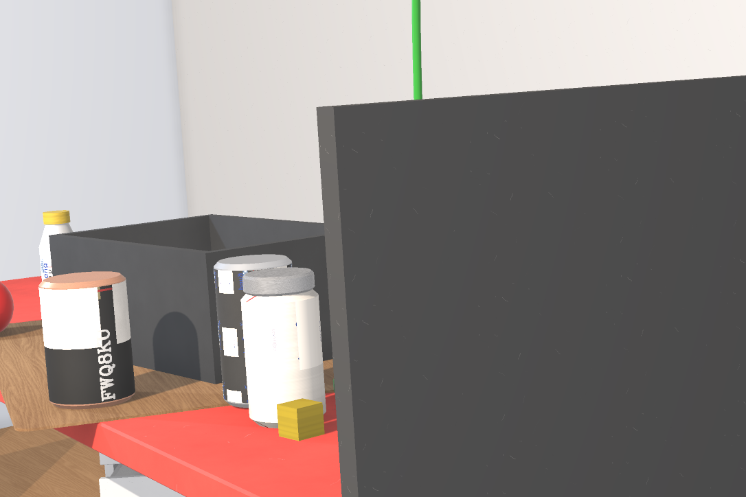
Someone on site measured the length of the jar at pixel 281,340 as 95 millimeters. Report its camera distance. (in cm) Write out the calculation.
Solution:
Real size = 9.5 cm (your figure)
Edges: (277, 268), (287, 402)
Size in the image = √((287 − 277)² + (402 − 268)²) = 134 px
Focal length ≈ 1530 px
Depth = focal length × real size ÷ size in the image = 1530 × 9.5 ÷ 134 = 108.5 cm
